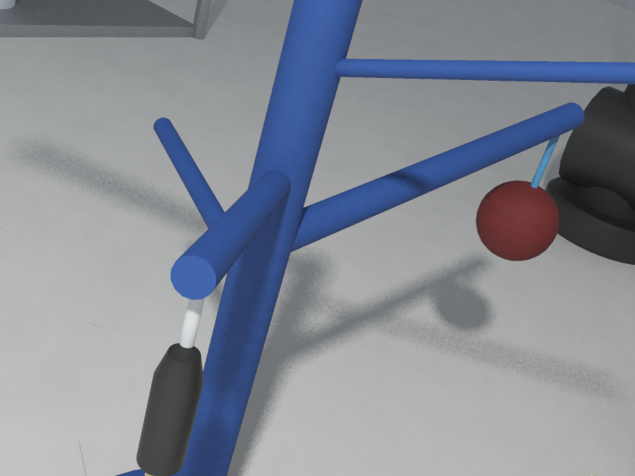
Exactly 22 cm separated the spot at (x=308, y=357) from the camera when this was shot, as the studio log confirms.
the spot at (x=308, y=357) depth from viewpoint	22 cm
